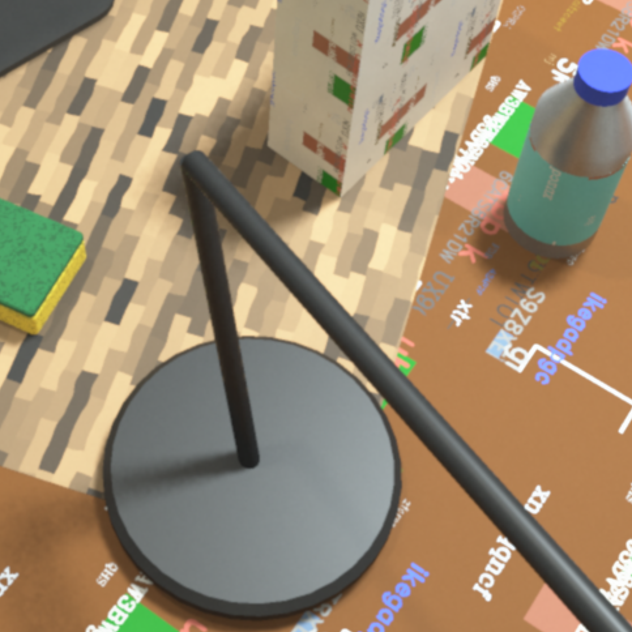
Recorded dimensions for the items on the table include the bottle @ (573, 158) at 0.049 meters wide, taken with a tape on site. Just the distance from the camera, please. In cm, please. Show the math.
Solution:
Actual size ≈ 4.9 cm (your figure)
Opposite edges: (527, 132), (622, 173)
Size in pixels = √((622 − 527)² + (173 − 132)²) = 103 px
Focal length ≈ 1380 px
Depth = focal length × actual size ÷ size in pixels = 1380 × 4.9 ÷ 103 = 65.7 cm
